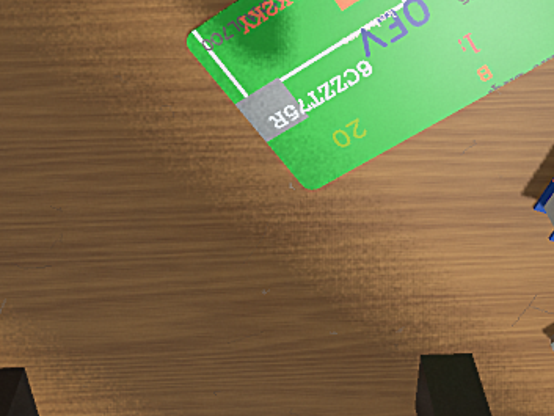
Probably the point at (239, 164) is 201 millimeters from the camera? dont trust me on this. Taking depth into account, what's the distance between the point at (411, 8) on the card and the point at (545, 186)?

65 millimeters

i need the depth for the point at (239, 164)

188 millimeters

